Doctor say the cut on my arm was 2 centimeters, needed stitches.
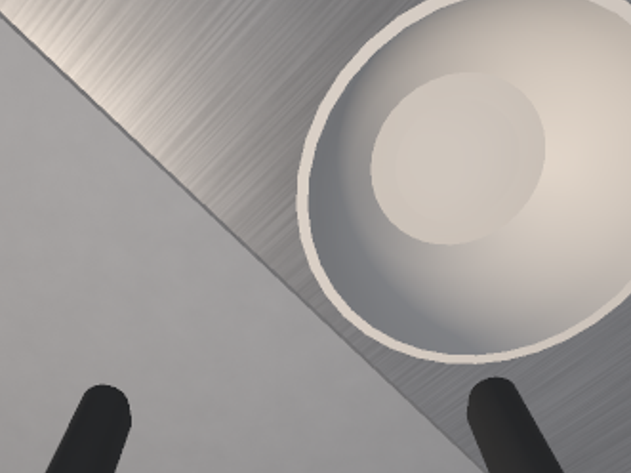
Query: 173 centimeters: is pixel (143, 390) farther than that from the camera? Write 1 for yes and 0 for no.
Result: 0
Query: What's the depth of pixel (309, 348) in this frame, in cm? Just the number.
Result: 113.8
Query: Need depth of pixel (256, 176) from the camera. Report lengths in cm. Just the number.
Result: 19.9
